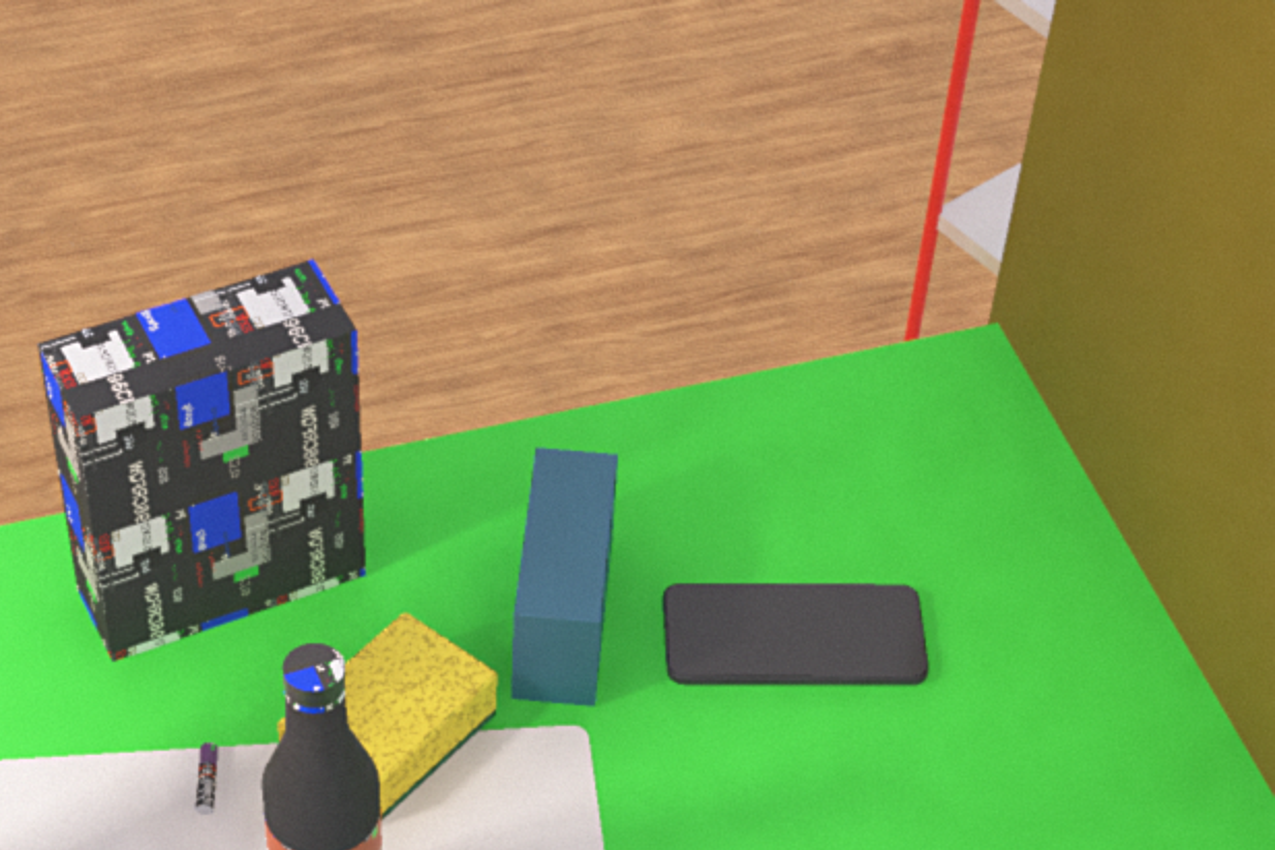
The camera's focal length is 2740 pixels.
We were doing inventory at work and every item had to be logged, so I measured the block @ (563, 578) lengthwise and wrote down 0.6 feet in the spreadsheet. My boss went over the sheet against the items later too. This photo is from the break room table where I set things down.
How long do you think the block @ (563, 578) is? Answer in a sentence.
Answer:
The true length of the block @ (563, 578), not its pixel size, is 0.6 feet.
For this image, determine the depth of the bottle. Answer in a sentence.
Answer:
The bottle sits 5.5 feet from the camera.
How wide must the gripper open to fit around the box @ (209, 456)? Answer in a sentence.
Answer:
Measured across, the box @ (209, 456) comes to 0.7 feet.
